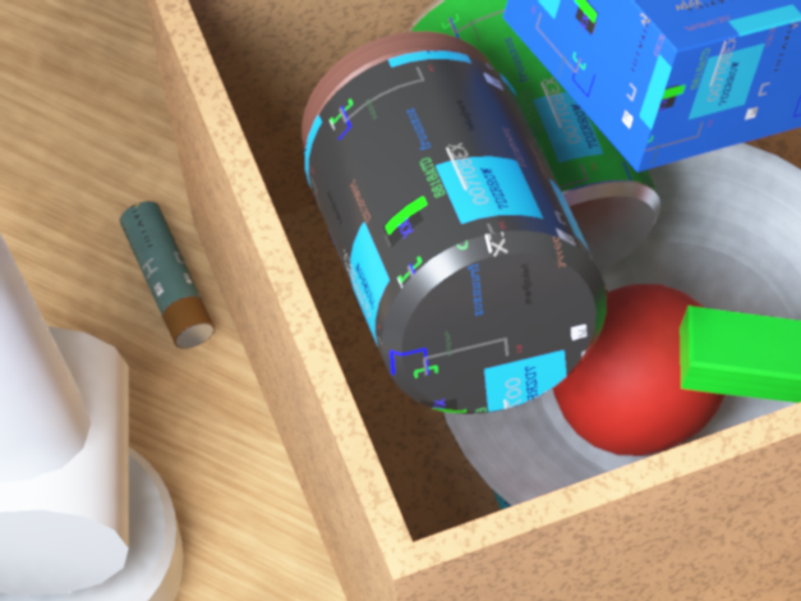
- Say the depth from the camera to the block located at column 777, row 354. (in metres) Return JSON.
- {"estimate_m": 2.35}
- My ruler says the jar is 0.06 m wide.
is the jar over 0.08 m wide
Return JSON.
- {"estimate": false}
